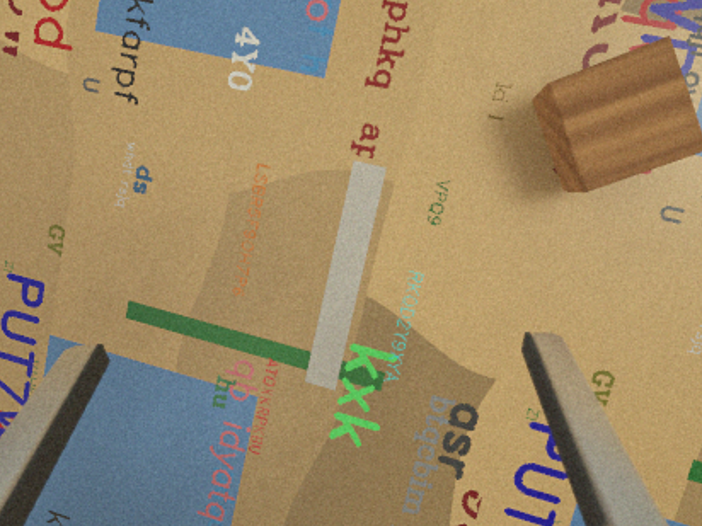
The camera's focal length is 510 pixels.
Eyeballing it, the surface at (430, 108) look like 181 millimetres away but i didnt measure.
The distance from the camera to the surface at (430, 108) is 162 millimetres.
